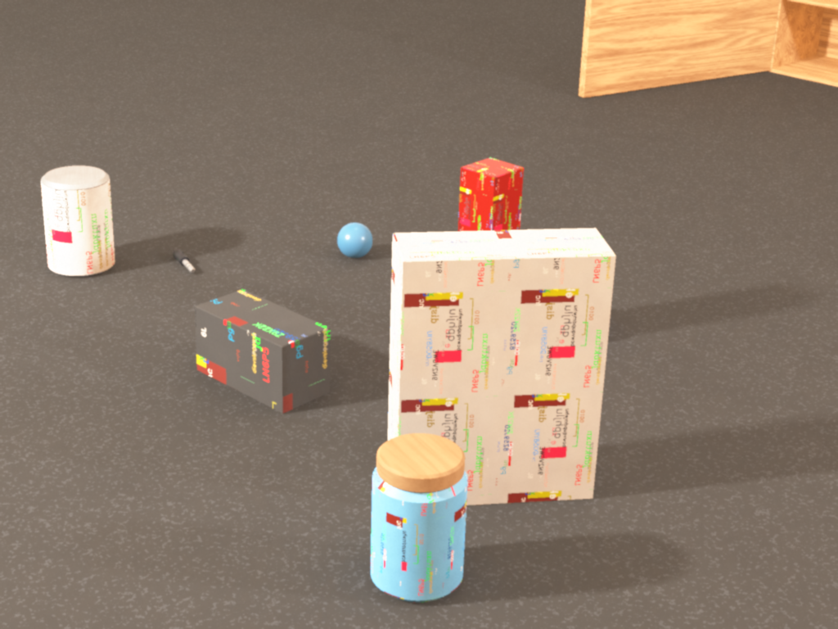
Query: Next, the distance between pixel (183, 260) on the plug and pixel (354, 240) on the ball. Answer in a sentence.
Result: The straight-line distance between pixel (183, 260) on the plug and pixel (354, 240) on the ball is 0.198 meters.
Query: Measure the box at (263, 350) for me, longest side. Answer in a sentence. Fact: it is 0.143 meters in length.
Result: The true length of the box at (263, 350), not its pixel size, is 0.143 meters.
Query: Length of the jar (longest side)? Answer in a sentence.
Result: The overall length of the jar works out to 0.123 meters.
